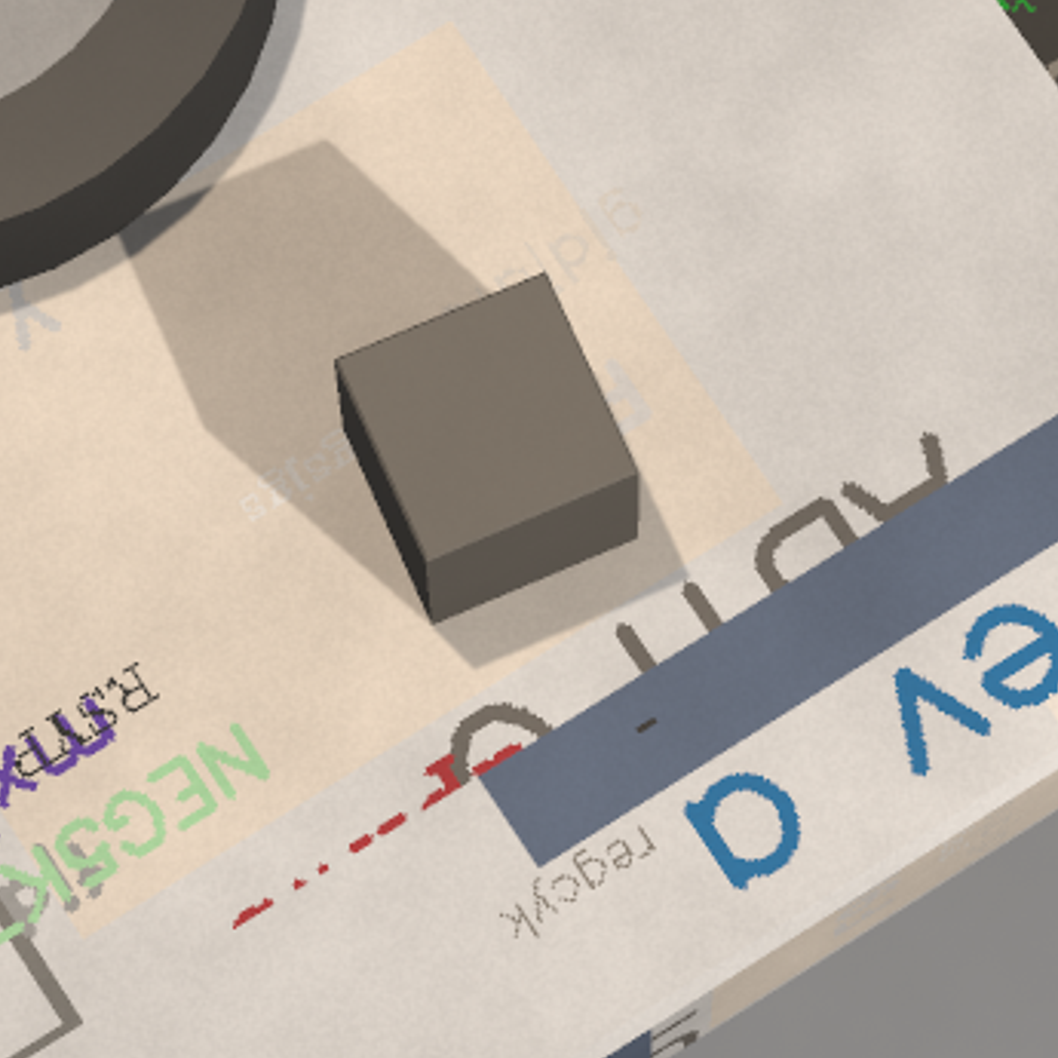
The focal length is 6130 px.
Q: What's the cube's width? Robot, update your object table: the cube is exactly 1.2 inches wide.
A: Using the given value, 1.2 inches.
